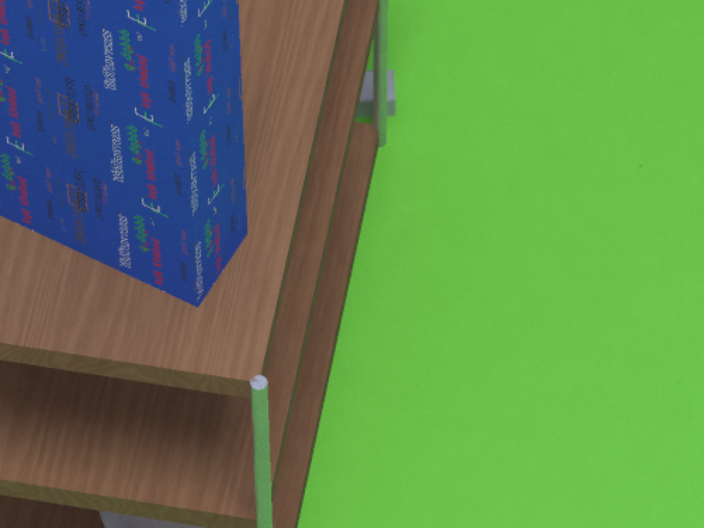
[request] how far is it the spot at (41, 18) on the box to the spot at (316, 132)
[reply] 27 centimetres.
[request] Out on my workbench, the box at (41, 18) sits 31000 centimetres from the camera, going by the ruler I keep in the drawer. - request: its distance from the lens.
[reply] About 206 centimetres, going by the photo. Is 31000 centimetres a typo?
